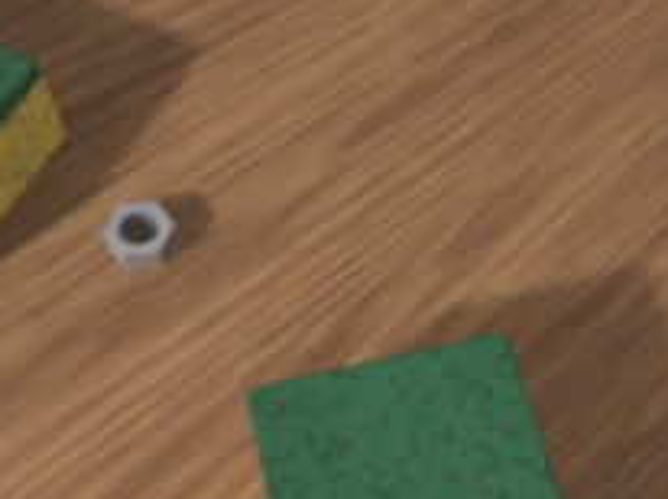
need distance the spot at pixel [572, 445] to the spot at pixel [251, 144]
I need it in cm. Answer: 12.9 centimeters
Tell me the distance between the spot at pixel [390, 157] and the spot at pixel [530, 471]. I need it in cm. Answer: 12 centimeters
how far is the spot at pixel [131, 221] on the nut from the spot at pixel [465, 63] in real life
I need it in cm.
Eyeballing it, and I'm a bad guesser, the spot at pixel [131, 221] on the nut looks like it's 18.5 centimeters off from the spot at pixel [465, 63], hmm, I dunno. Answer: 11.5 centimeters
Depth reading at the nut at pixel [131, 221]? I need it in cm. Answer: 27.8 centimeters
